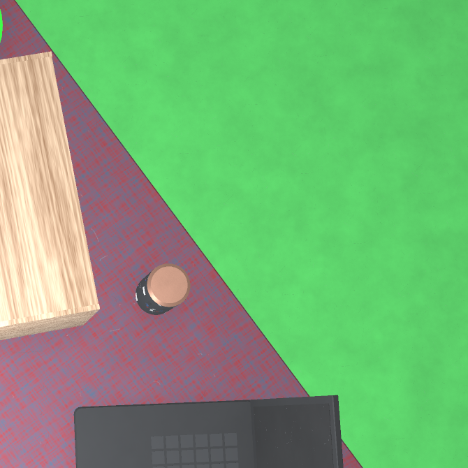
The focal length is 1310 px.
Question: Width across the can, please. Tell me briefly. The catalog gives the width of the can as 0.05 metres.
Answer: 0.05 metres

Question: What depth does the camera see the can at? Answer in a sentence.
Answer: The camera is 1.55 metres from the can.

